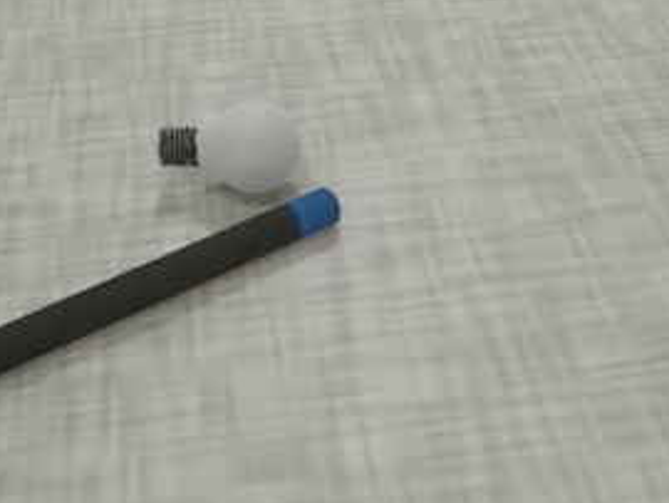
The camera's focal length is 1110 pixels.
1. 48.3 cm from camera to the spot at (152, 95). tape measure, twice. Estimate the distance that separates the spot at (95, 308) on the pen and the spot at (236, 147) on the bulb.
approx. 8.2 cm
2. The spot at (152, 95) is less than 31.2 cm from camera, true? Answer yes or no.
no
